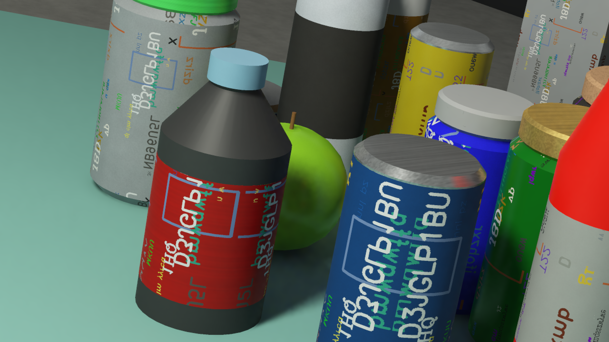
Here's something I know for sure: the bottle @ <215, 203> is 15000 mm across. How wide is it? I think there's been a mix-up: it looks like 68 mm, not 15000 mm.
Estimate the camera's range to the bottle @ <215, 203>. 771 mm.
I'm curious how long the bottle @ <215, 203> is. 149 mm.
